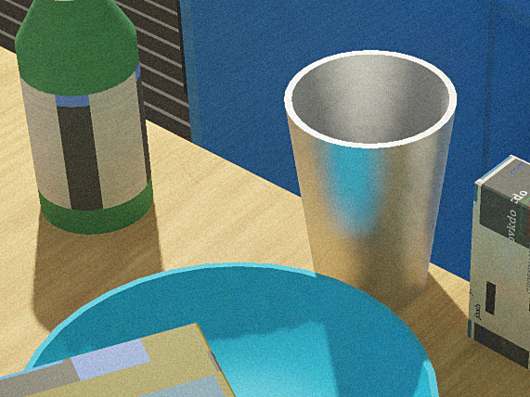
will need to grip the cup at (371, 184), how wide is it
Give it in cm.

6.5 centimeters

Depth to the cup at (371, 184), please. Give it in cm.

74 centimeters

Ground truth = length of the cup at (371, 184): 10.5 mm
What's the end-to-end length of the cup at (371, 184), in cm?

Roughly 10.5 centimeters. The 10.5 mm figure must have the wrong number or unit.

